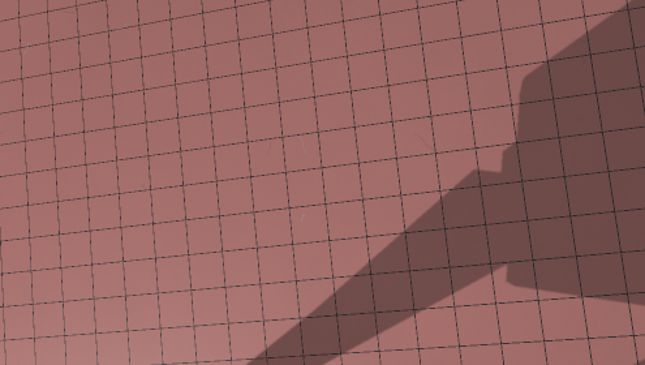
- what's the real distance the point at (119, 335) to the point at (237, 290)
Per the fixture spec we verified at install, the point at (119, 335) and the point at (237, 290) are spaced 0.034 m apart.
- 0.034 m
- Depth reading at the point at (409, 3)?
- 0.134 m
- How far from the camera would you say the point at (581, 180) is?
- 0.123 m
